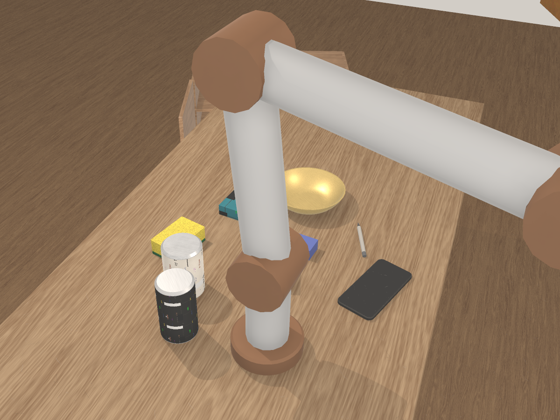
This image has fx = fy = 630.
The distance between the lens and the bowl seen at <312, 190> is 145.2 cm.
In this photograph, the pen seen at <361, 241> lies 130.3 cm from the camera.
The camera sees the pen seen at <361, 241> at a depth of 130.3 cm.
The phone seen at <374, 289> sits 118.7 cm from the camera.
